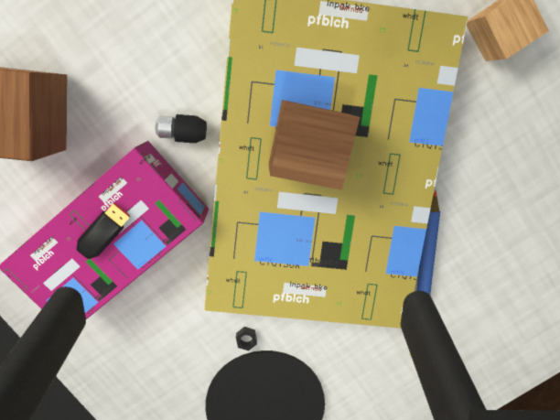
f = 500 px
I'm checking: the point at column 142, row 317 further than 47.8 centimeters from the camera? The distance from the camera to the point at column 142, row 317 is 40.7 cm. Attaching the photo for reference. nope
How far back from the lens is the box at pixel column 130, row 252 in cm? 34.7 centimeters
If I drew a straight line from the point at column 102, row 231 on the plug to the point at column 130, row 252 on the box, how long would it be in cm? 2.5 centimeters
